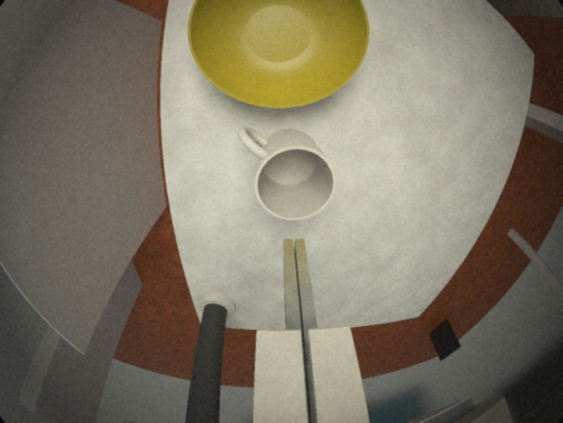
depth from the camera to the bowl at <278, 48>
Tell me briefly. Around 20.7 centimeters.
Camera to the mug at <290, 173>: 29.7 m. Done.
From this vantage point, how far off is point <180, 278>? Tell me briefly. About 131.2 centimeters.
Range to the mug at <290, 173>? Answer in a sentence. It looks closer to 29.7 centimeters, so I'd double-check that 29.7 m.
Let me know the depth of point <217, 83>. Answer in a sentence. The camera is 18.9 centimeters from point <217, 83>.
